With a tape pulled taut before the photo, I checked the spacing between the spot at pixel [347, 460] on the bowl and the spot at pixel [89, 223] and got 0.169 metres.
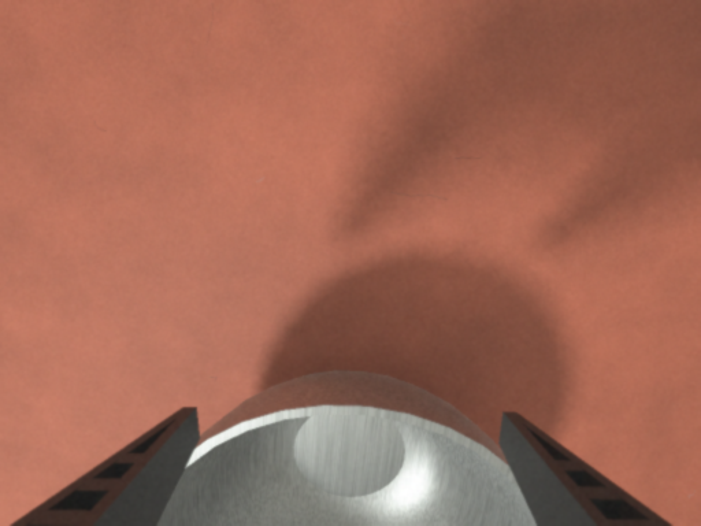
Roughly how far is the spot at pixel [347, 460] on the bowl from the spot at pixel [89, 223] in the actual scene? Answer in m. It comes to 0.169 metres.
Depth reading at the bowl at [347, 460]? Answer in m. It's 0.175 metres away.
